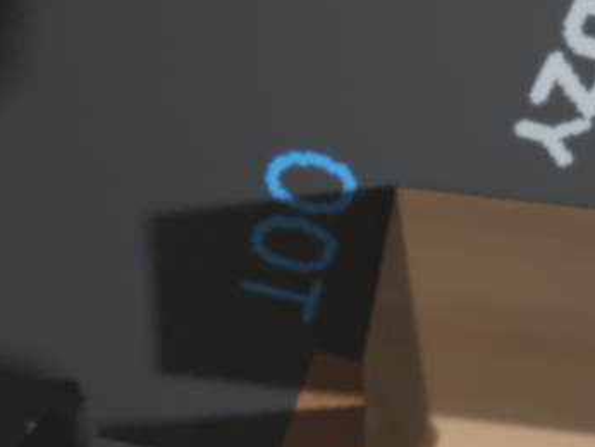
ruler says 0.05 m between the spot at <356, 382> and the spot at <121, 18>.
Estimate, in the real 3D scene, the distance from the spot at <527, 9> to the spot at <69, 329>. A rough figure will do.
0.06 m
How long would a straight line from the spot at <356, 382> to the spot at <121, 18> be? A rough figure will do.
0.05 m
